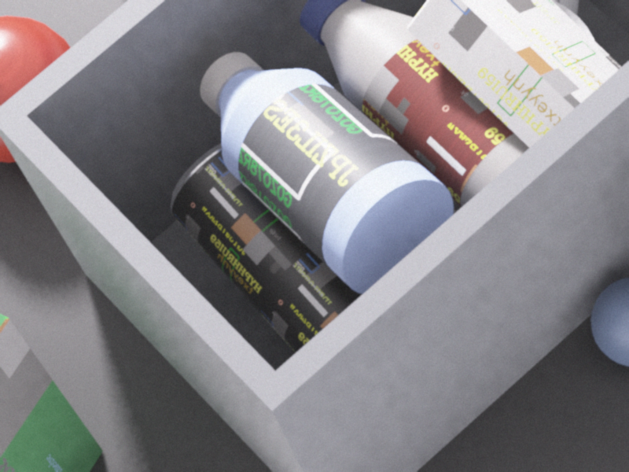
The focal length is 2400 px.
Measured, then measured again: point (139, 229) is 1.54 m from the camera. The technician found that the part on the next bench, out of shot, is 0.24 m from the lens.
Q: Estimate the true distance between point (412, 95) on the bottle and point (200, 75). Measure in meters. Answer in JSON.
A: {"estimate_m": 0.16}
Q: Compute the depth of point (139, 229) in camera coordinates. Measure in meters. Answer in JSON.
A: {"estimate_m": 1.54}
